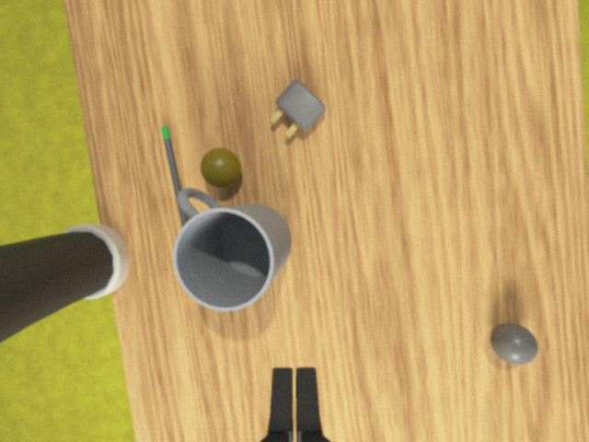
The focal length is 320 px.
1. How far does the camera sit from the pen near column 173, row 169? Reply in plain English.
The pen near column 173, row 169 is at a depth of 36.1cm.
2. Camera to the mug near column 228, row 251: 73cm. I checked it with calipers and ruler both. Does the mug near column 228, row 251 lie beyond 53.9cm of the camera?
yes
